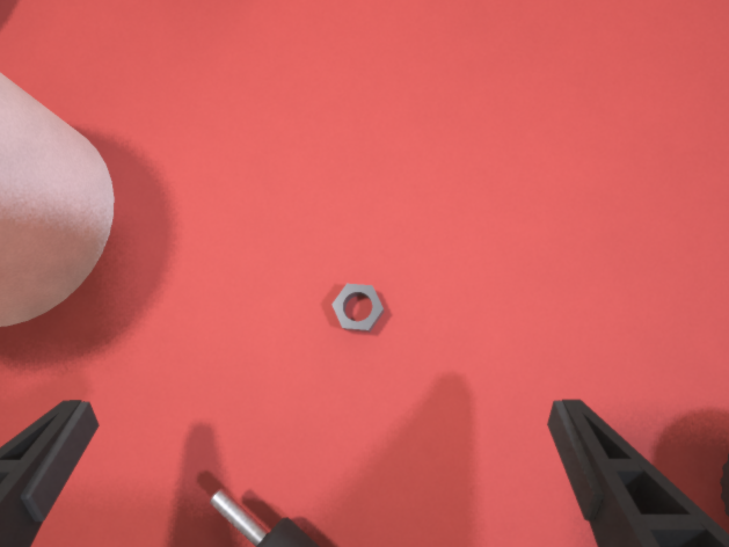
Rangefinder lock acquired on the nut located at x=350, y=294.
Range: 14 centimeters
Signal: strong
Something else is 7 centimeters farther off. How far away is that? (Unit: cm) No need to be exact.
21 centimeters
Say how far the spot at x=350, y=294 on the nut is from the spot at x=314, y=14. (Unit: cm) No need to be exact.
approx. 10 centimeters
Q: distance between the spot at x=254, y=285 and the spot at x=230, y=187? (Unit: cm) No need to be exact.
approx. 3 centimeters
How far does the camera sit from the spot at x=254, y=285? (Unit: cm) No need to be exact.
approx. 15 centimeters
